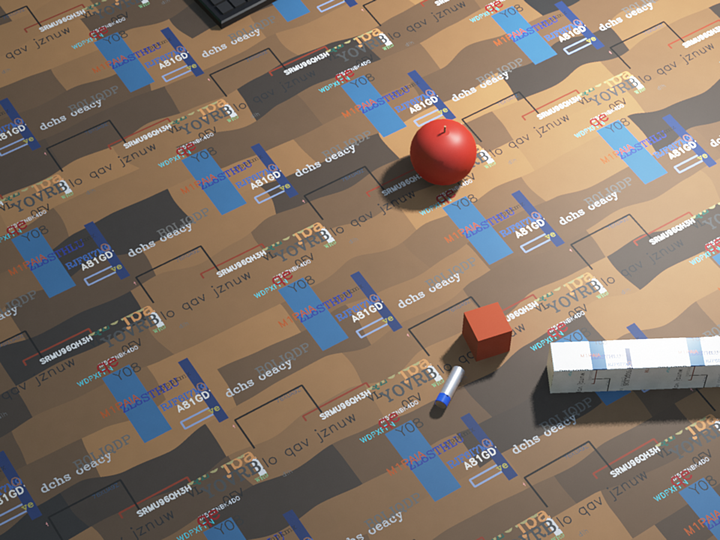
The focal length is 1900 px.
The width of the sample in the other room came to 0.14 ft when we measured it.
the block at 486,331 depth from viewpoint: 6.8 ft
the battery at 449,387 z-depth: 6.8 ft
